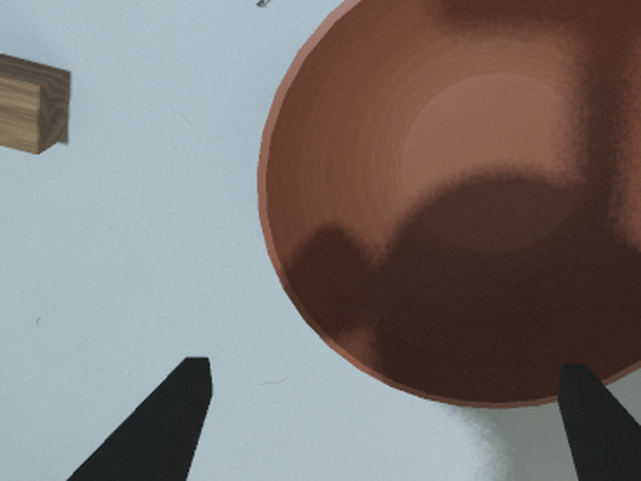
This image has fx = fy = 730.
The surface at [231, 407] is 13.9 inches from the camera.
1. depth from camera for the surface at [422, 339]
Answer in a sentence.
The range from the camera to the surface at [422, 339] is 11.5 inches.
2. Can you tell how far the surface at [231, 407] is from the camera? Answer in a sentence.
The z-distance from the camera to the surface at [231, 407] is 13.9 inches.
